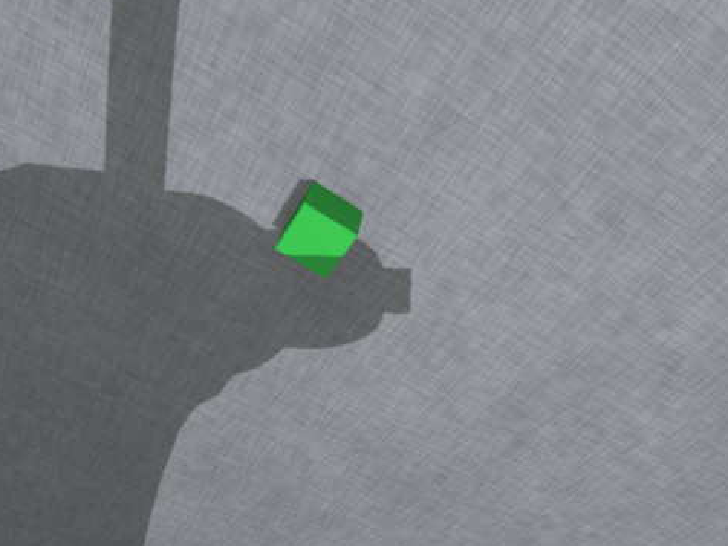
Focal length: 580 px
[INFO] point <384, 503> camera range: 0.298 meters
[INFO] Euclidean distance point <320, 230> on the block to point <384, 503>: 0.17 meters
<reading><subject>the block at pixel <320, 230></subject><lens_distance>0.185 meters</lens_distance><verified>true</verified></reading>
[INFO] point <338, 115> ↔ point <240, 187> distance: 0.043 meters
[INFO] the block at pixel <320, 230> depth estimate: 0.185 meters
